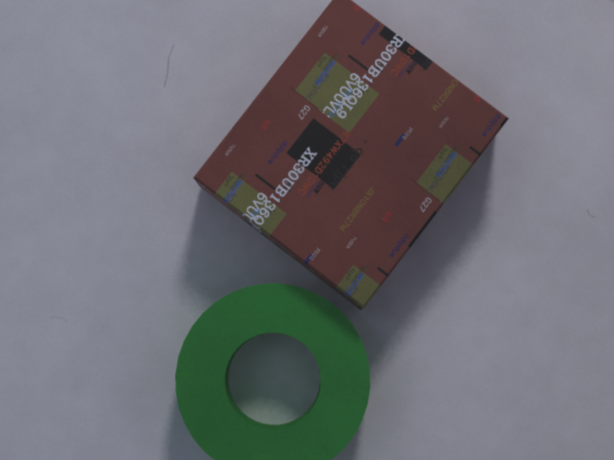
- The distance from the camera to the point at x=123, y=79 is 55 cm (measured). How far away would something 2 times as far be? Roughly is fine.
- Going by the figure you gave, it's 110 cm.
